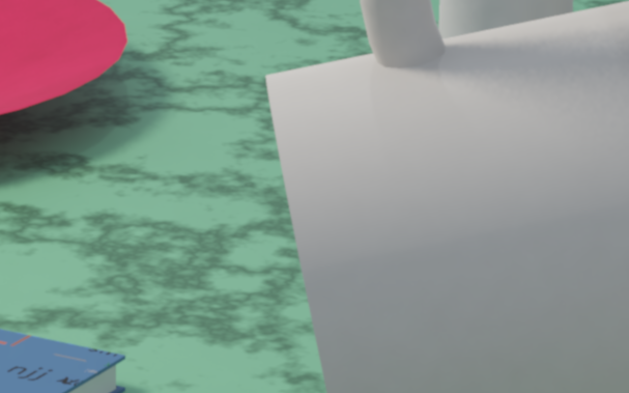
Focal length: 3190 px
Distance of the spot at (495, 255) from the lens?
Around 17 inches
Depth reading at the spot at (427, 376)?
Around 17.1 inches
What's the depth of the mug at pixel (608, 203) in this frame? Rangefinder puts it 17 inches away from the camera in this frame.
17 inches
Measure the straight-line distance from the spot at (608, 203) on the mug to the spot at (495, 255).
Around 0.7 inches
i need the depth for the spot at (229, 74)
Around 42.7 inches
